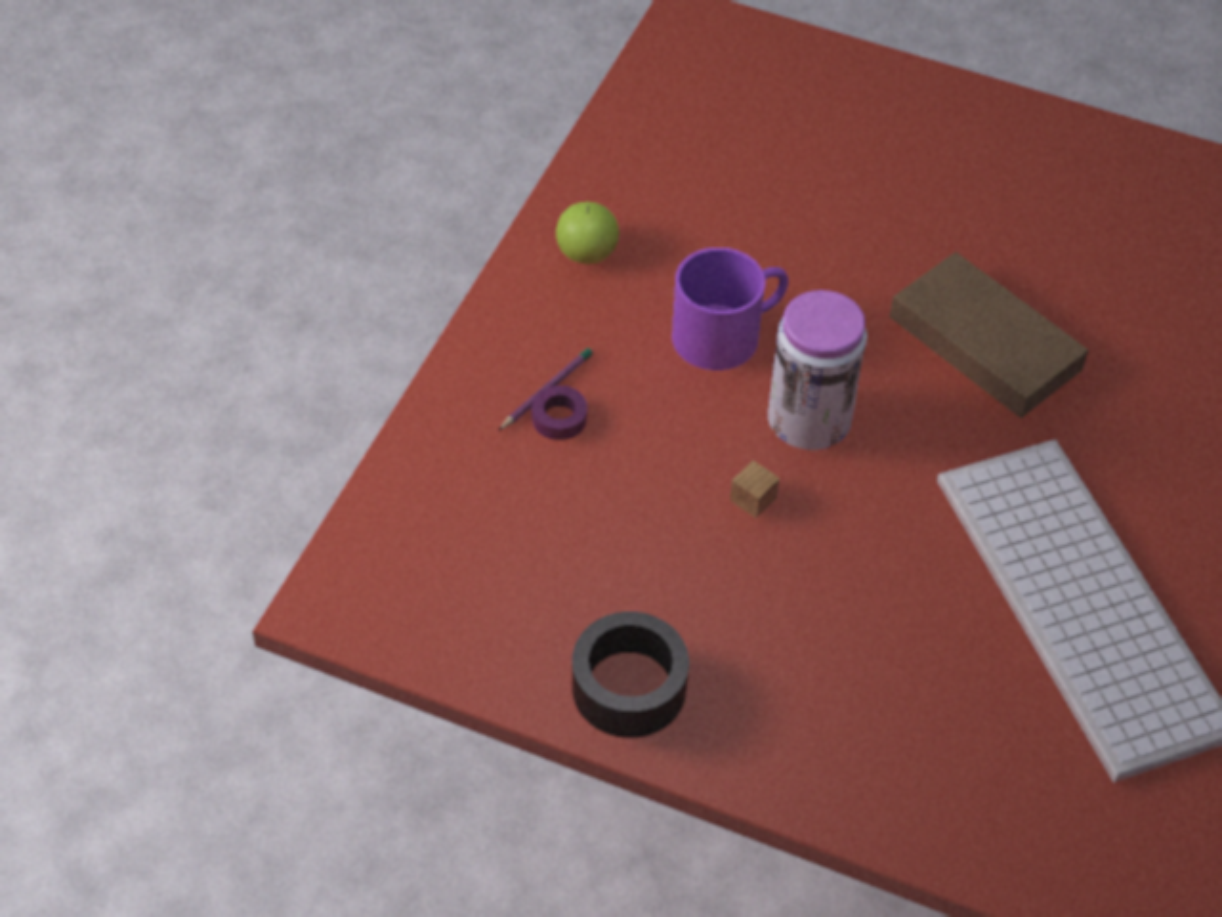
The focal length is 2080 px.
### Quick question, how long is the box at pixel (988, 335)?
0.19m.

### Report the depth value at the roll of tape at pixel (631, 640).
1.91m.

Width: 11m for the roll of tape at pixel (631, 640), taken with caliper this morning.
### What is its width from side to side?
11m can't be right. It looks like about 0.1m.

